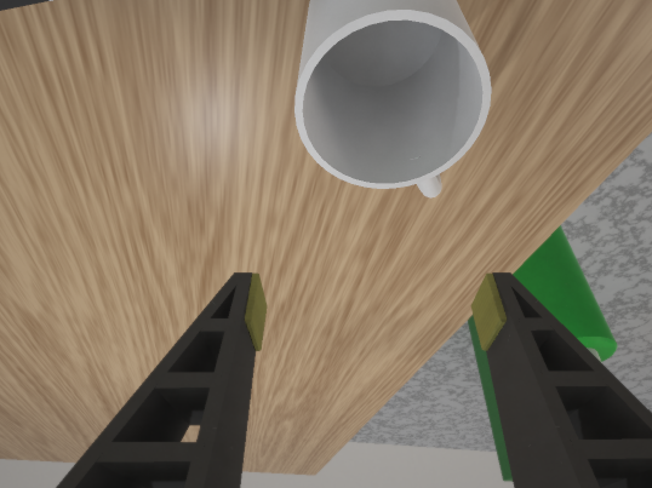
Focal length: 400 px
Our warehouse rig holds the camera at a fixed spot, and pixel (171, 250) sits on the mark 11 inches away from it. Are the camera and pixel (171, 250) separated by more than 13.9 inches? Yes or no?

no

